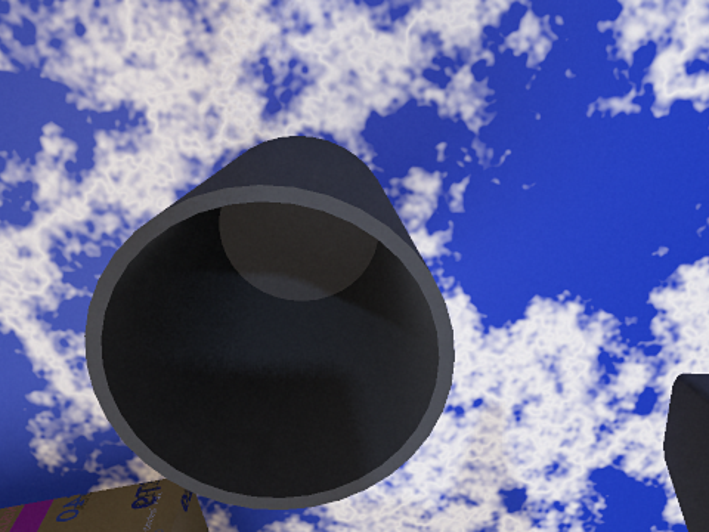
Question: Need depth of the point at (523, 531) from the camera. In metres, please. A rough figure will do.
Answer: Approximately 0.27 m.

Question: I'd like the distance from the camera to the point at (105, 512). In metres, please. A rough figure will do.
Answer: Approximately 0.25 m.

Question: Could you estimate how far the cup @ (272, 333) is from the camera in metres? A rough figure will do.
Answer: Approximately 0.22 m.

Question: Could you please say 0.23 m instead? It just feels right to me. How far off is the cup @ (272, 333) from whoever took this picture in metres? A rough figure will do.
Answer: Approximately 0.22 m.

